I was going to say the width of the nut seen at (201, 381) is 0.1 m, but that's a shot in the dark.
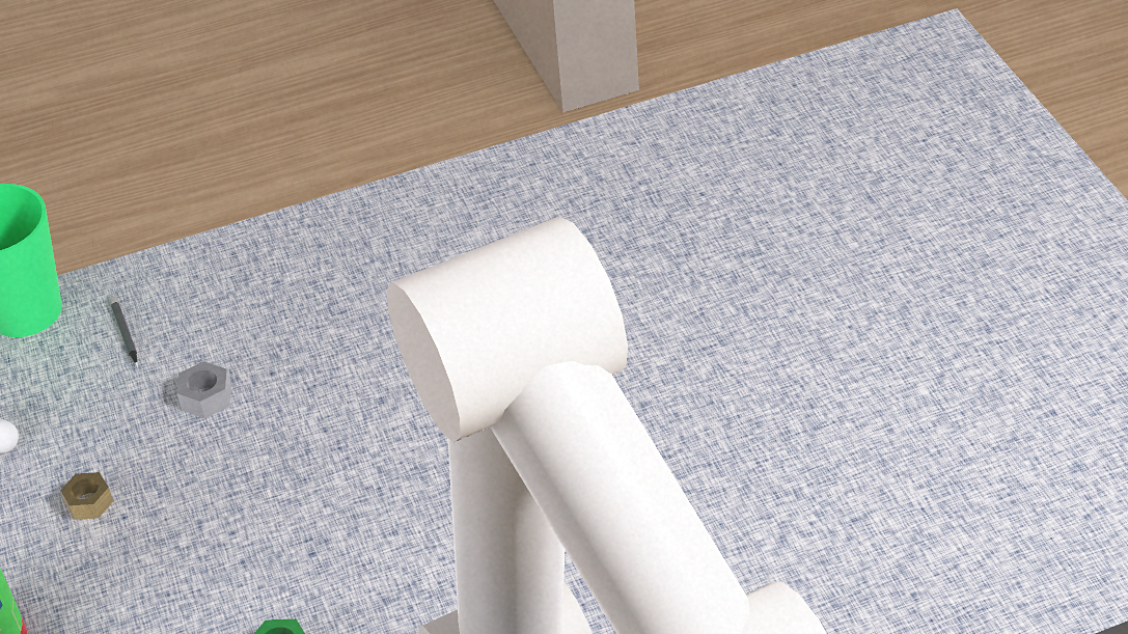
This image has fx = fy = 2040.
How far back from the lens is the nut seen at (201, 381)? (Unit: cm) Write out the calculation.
Actual size ≈ 4.2 cm
Opposite edges: (179, 398), (230, 381)
Size in pixels = √((230 - 179)² + (398 - 381)²) = 54 px
Distance from the camera = focal length × actual size / size in pixels = 2040 × 4.2 / 54 = 158.7 cm
